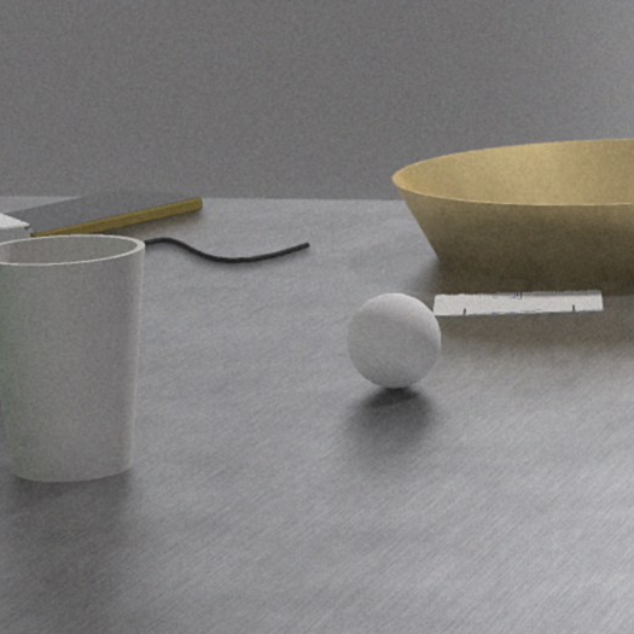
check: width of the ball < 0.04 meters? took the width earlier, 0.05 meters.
No.

